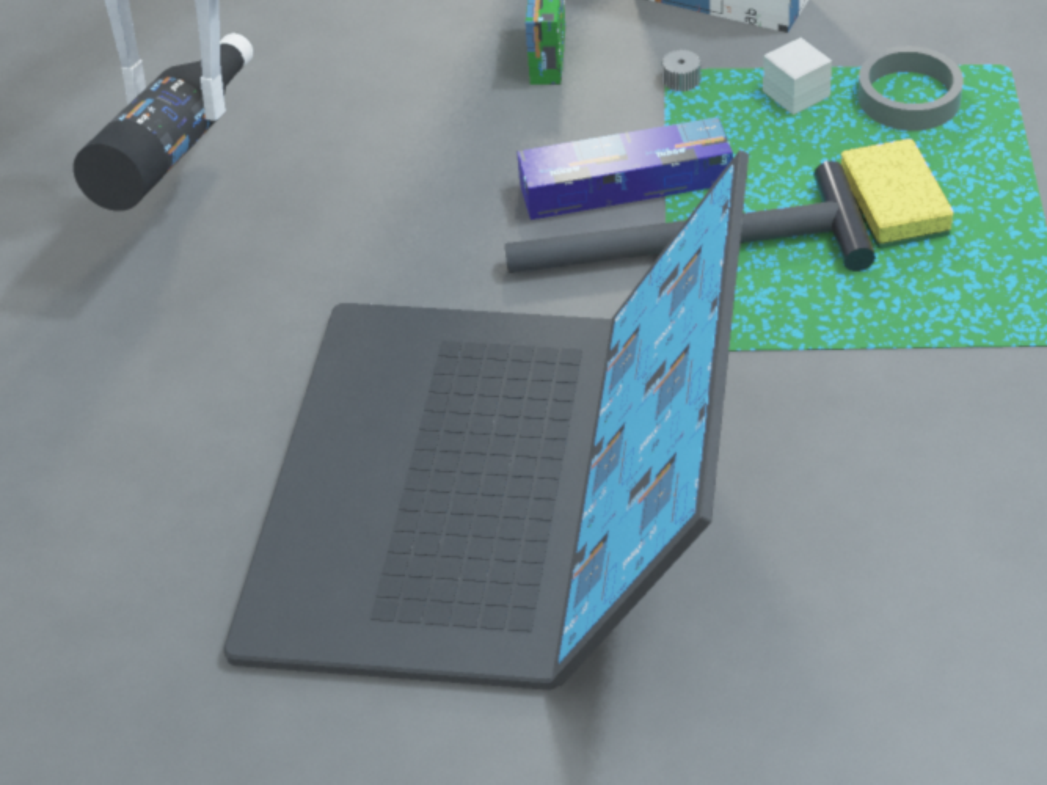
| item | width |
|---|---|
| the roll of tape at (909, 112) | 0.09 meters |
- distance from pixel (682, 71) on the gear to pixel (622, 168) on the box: 0.16 meters
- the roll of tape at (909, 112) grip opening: 0.09 meters
